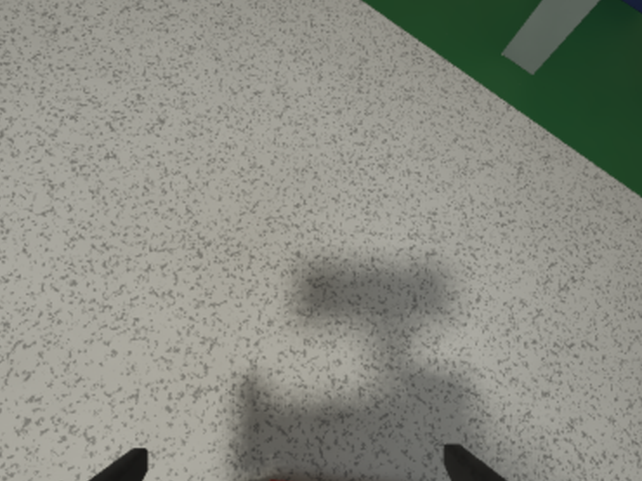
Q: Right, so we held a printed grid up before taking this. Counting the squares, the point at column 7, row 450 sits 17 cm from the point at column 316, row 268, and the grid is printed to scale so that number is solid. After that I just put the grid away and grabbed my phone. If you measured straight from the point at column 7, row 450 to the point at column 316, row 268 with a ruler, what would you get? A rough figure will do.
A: It comes to 17 cm.
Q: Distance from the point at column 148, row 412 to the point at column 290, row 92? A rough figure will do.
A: It comes to 22 cm.
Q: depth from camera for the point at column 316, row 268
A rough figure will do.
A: It's 25 cm away.
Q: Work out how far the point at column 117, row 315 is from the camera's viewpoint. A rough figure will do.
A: The camera is 21 cm from the point at column 117, row 315.
